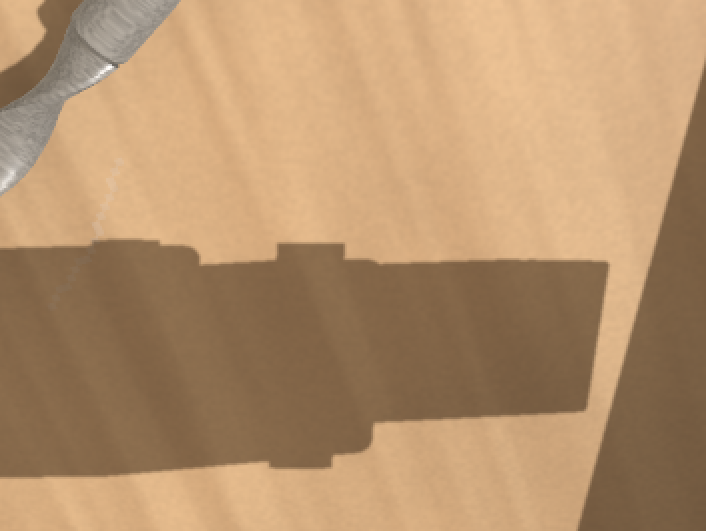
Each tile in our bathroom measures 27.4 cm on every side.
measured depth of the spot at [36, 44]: 12 cm
